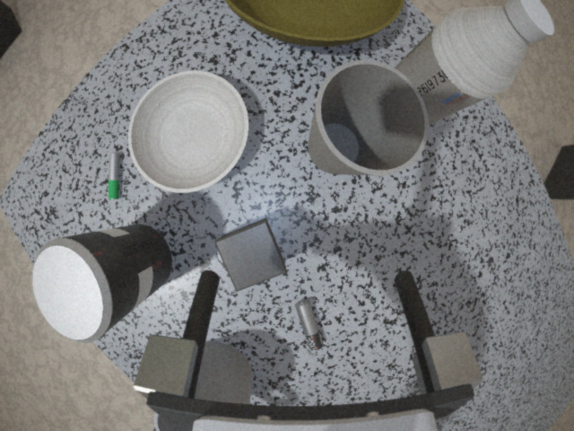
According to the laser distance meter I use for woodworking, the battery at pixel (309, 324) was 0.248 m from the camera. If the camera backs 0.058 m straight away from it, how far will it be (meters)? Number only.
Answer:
0.306
